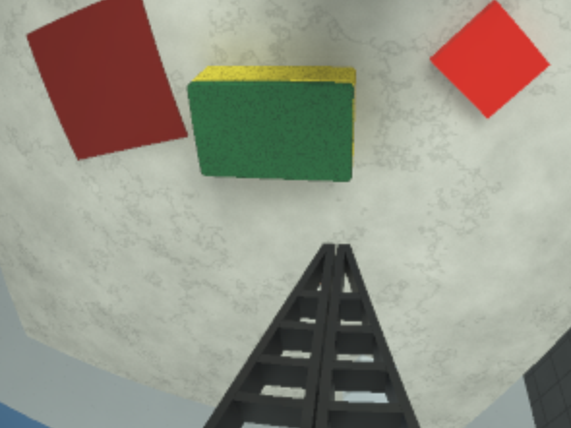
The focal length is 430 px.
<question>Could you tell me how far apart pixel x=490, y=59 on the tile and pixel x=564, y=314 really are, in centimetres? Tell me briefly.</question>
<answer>Estimated: 28 centimetres.</answer>
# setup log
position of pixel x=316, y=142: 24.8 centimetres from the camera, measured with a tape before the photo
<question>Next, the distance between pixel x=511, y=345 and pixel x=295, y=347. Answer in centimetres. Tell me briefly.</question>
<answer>I get 38.5 centimetres.</answer>
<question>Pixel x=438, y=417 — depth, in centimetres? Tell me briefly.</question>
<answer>That's 50.3 centimetres.</answer>
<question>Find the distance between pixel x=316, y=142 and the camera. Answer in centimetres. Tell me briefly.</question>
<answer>The depth is 24.8 centimetres.</answer>
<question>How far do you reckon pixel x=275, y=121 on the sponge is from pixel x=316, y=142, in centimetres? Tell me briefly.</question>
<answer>It comes to 2.7 centimetres.</answer>
